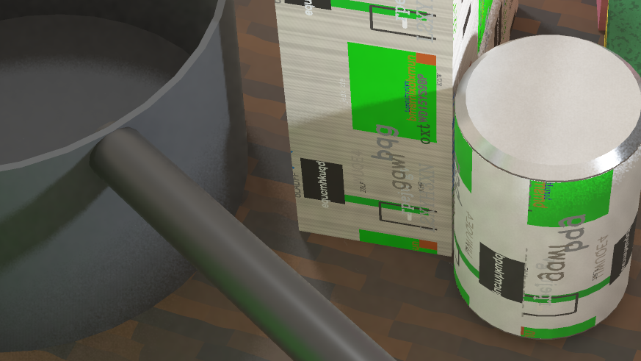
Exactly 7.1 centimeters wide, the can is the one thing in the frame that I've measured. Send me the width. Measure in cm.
7.1 centimeters
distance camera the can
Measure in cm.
62.3 centimeters
